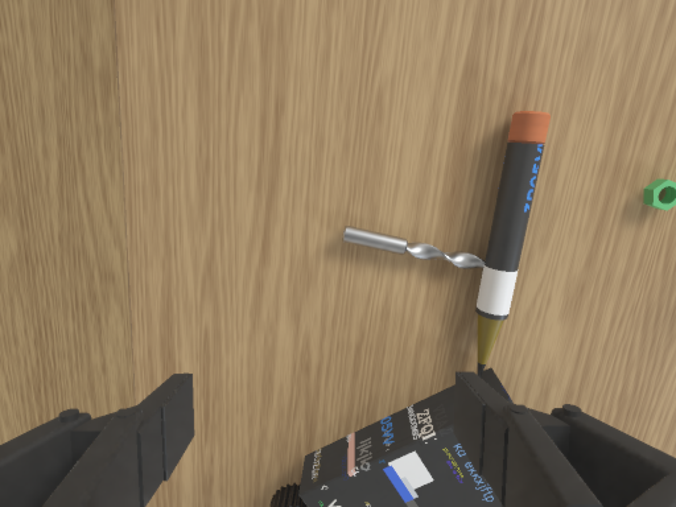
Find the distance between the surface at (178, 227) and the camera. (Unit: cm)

20.5 centimeters

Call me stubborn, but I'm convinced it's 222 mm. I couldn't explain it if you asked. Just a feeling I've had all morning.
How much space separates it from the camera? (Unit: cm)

20.5 centimeters

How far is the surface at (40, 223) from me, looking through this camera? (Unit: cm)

87.4 centimeters

